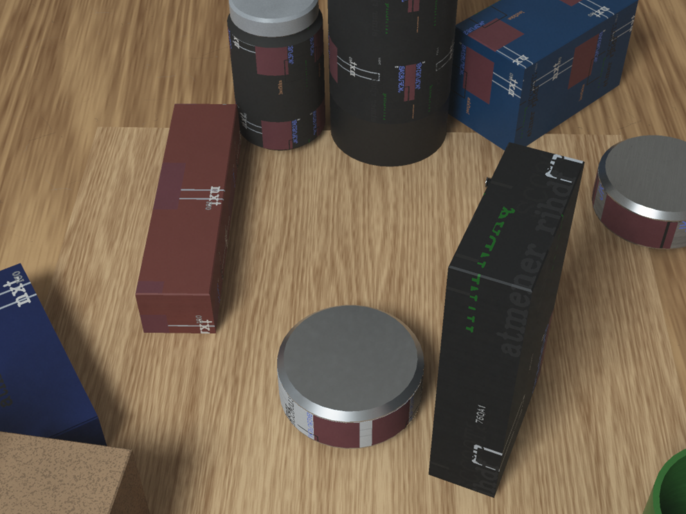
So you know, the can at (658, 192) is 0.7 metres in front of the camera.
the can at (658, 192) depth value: 0.7 metres.
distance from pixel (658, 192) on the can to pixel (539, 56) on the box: 0.124 metres.
